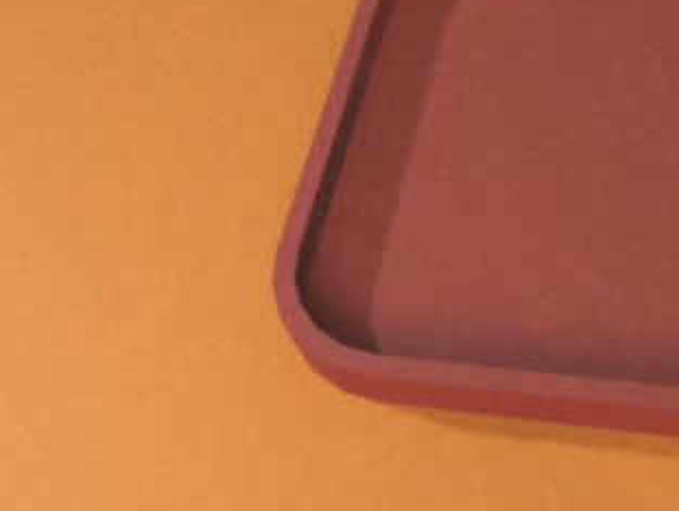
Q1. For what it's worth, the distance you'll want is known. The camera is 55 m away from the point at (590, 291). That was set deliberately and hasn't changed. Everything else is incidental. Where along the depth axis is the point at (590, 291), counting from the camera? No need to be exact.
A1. I think there's been a mix-up: it looks like 0.25 m, not 55 m.

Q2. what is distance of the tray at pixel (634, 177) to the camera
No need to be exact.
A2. Somewhere near 0.27 m.

